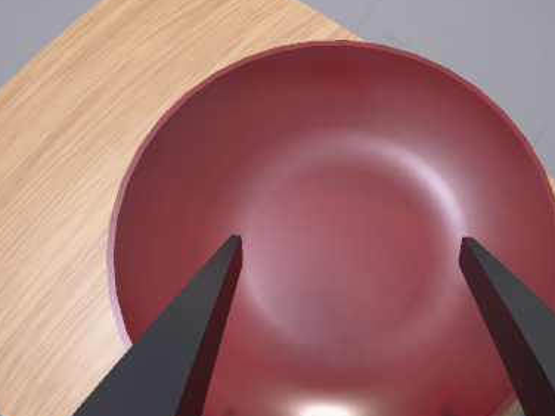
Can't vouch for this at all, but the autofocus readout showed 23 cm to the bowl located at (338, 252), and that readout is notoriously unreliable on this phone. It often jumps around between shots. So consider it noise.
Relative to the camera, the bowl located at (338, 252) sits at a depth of 18 cm.
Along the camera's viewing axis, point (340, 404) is 16 cm out.
